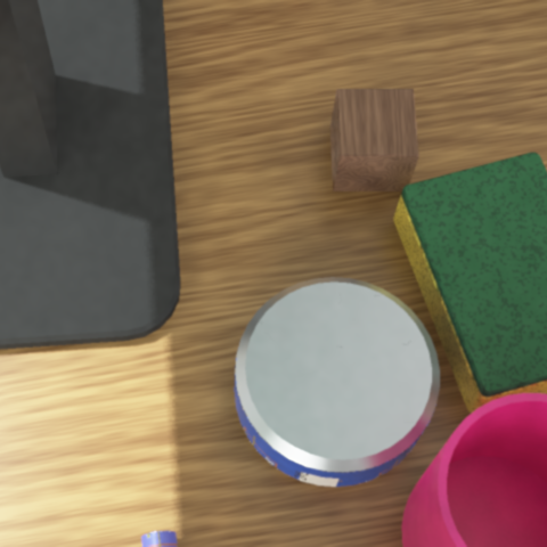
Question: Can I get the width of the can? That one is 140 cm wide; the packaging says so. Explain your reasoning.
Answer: 140 cm can't be right, so I'll go by the picture.
Distance ≈ 46.1 cm
Opposite edges: (235, 381), (439, 381)
Size in pixels = 439 − 235 = 204 px
Focal length ≈ 1120 px
Real size = distance × size in pixels / focal length = 46.1 × 204 / 1120 = 8.4 cm
